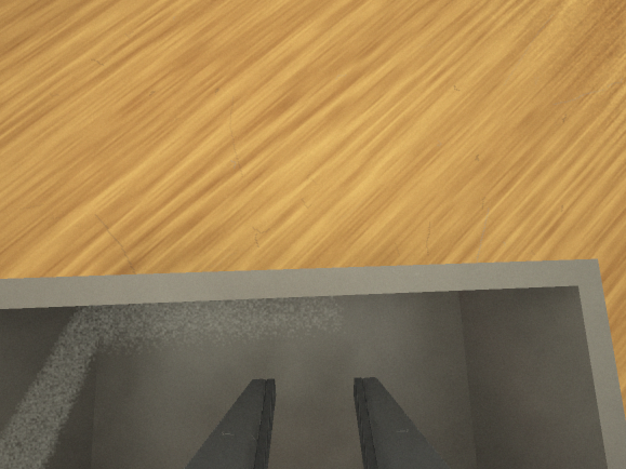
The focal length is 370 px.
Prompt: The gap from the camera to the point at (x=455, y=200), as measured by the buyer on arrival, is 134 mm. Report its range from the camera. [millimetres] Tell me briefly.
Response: According to the information above, 134 mm.

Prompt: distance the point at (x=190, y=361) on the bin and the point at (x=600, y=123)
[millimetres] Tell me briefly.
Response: 176 mm

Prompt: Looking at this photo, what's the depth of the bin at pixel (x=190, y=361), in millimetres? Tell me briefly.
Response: 115 mm.

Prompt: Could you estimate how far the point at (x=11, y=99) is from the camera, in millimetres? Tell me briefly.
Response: 126 mm.

